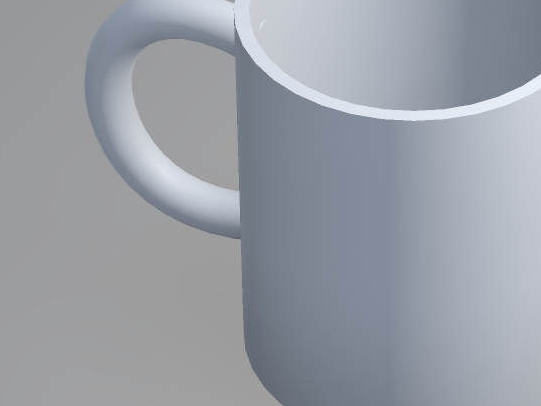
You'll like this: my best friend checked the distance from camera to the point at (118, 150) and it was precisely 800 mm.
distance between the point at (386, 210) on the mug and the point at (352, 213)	7 mm.
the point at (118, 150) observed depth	800 mm.
